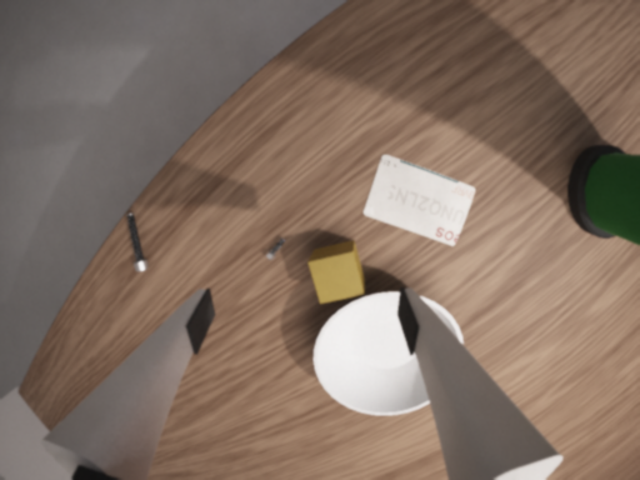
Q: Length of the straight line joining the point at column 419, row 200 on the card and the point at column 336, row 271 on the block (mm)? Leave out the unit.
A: 92
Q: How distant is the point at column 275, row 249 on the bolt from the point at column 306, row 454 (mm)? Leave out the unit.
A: 275
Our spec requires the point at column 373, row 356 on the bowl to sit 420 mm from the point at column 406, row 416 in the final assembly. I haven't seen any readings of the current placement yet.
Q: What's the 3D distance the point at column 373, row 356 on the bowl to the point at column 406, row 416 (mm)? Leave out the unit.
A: 98
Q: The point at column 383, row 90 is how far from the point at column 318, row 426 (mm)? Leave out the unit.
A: 358
